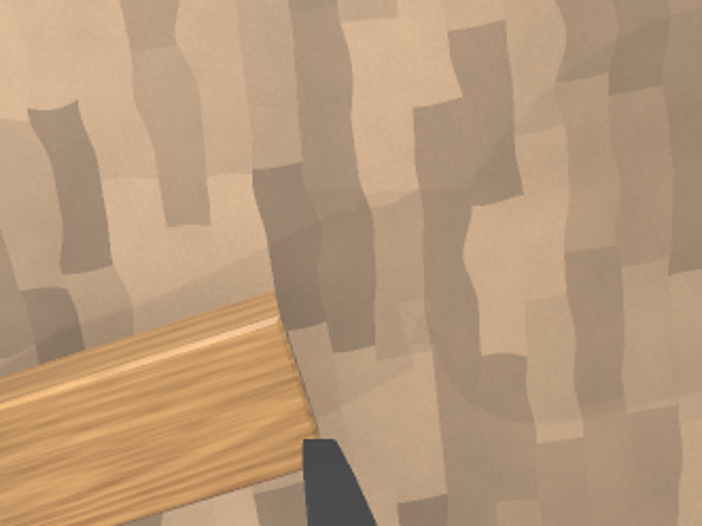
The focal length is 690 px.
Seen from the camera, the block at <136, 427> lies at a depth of 14cm.
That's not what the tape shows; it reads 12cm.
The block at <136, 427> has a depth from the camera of 12cm.
